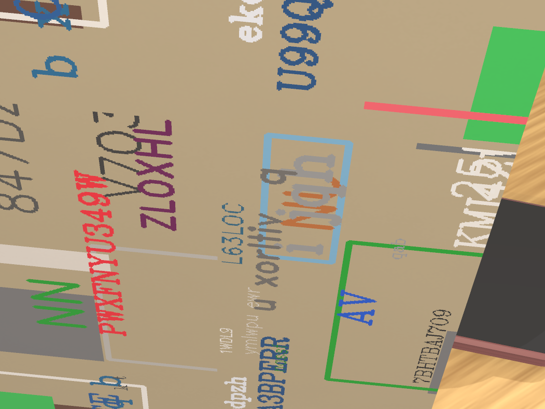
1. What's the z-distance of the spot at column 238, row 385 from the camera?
30.9 cm
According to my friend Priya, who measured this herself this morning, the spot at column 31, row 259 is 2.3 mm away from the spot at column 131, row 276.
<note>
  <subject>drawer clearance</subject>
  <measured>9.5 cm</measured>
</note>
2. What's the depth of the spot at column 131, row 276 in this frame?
27.1 cm
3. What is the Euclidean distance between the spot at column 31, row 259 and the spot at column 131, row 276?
Roughly 2.3 cm. The 2.3 mm figure must have the wrong number or unit.
